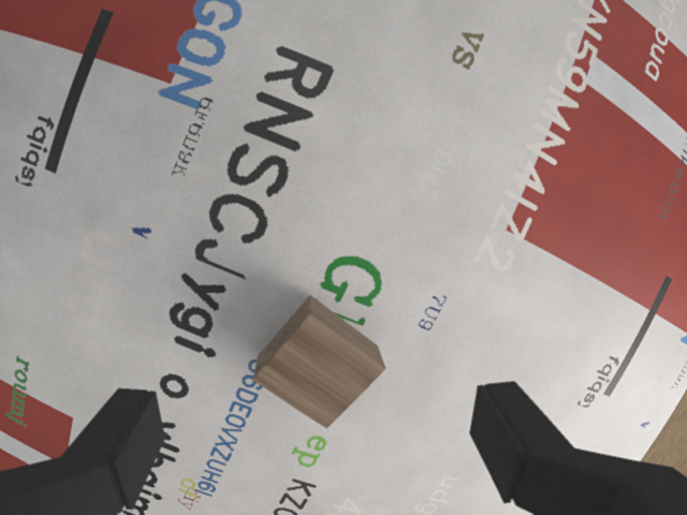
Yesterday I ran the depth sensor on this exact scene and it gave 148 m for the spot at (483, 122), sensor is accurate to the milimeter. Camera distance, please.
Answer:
About 148 millimeters, going by the photo. Is 148 m a typo?
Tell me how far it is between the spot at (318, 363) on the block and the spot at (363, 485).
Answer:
77 millimeters.
